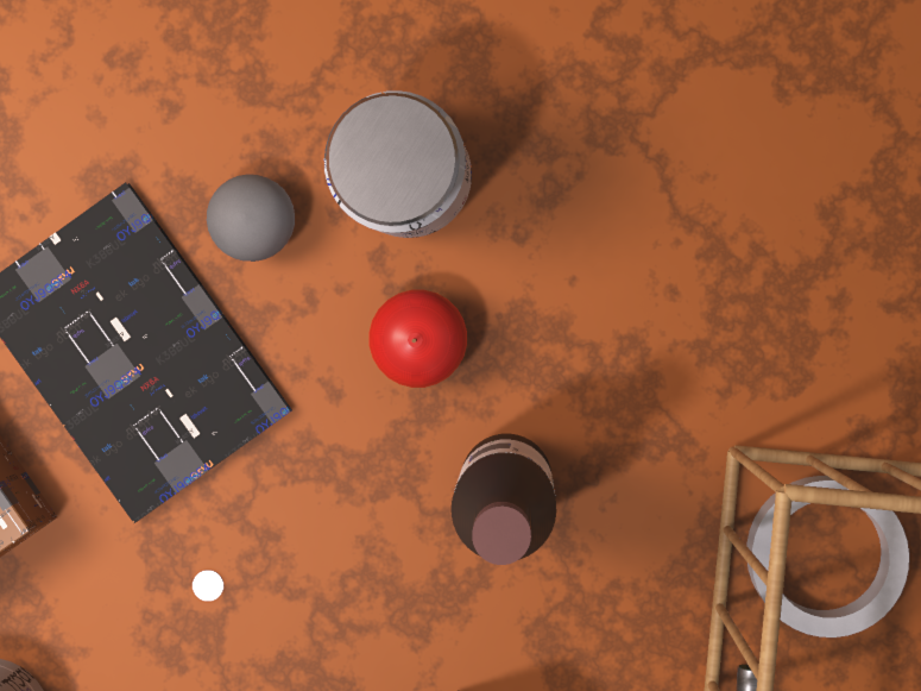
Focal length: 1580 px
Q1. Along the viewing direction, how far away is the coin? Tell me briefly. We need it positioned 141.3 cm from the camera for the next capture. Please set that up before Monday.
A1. Maybe 103.2 cm.

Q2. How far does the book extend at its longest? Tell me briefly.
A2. Roughly 18.2 cm at its longest.

